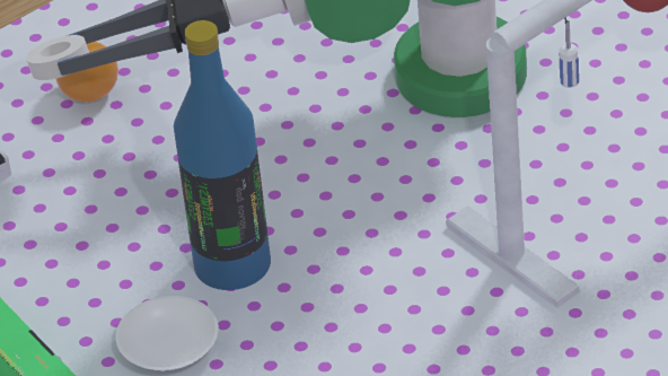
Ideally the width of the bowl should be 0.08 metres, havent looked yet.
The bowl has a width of 0.1 metres.
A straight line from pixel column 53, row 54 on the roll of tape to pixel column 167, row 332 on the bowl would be 0.33 metres long.
